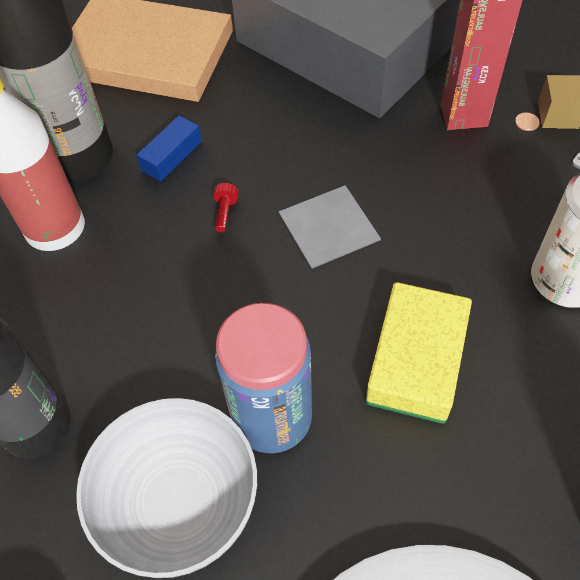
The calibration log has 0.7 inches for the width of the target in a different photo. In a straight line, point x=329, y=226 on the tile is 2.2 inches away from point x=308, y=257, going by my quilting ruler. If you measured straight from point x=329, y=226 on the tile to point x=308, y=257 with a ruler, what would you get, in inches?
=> 2.2 inches.
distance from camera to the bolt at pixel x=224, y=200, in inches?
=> ~38 inches.
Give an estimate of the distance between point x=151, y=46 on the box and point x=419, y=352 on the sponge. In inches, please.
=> ~25 inches.
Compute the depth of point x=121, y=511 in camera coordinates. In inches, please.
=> ~30.1 inches.
